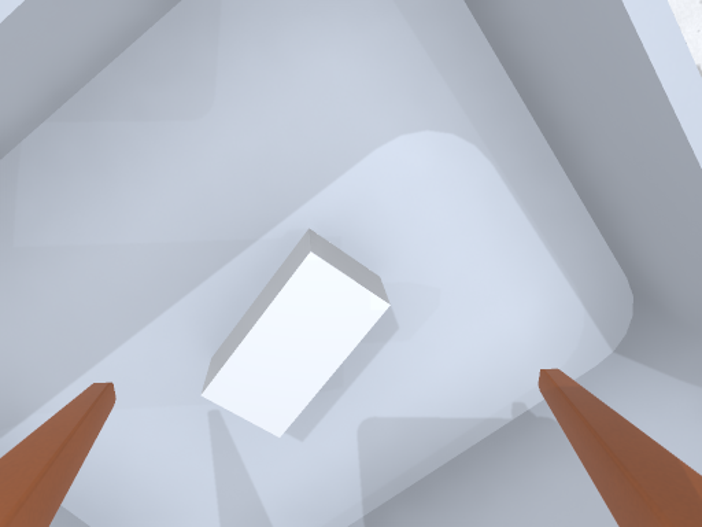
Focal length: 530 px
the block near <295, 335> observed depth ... 15.8 cm
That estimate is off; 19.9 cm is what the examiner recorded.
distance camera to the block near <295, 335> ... 19.9 cm
